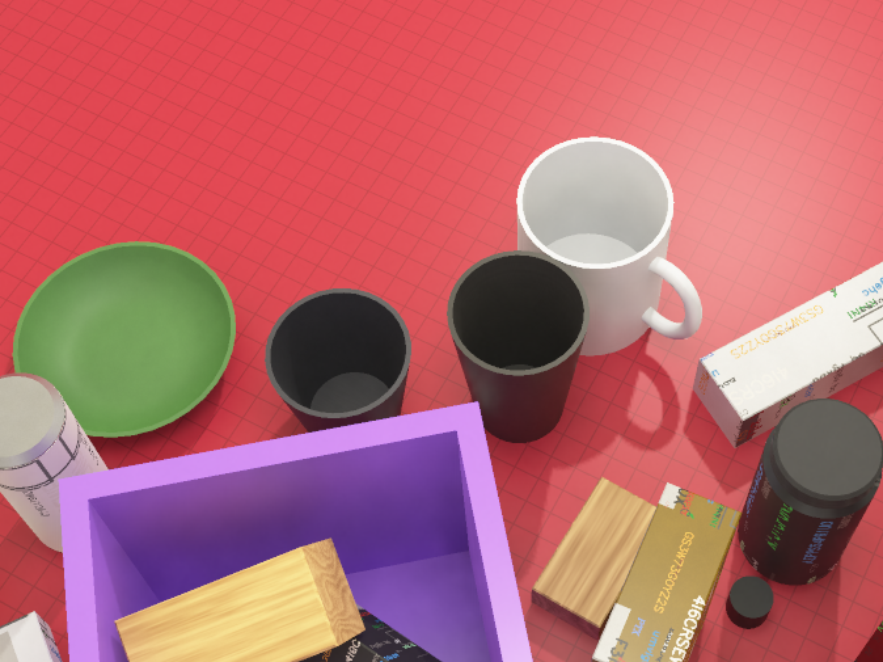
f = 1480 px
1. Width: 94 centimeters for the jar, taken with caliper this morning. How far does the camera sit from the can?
74.4 centimeters.
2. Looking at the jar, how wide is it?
94 centimeters can't be right. It looks like about 5.8 centimeters.
